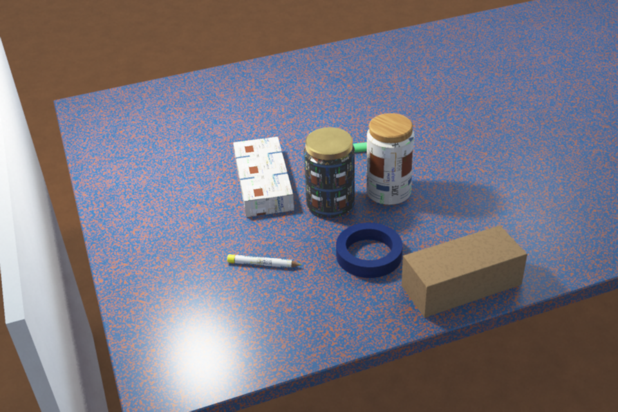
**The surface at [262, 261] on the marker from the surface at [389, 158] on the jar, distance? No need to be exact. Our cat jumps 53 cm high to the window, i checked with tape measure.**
Around 27 cm.

